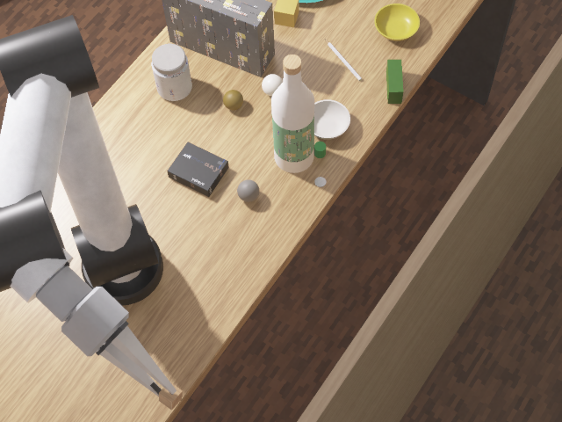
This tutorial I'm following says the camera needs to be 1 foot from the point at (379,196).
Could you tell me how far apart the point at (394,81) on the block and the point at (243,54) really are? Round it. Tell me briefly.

It's about 1 foot.

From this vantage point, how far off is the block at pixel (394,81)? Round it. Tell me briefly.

6 feet, roughly.

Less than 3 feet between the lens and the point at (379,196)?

nope

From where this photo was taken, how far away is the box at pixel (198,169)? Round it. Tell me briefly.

I'd say 6 feet.

